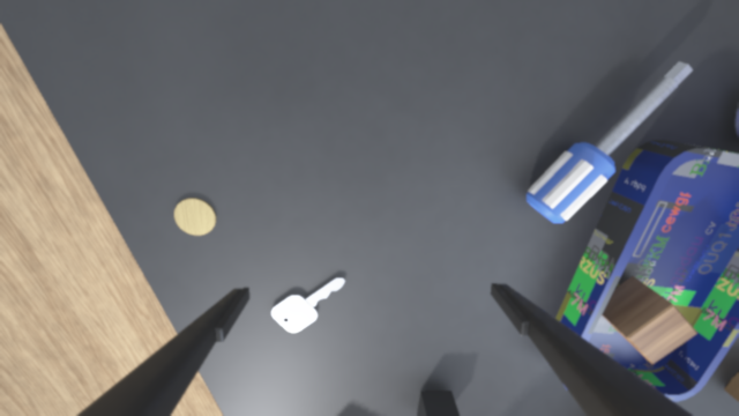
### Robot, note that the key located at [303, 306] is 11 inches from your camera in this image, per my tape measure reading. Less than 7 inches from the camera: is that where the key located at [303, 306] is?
No.

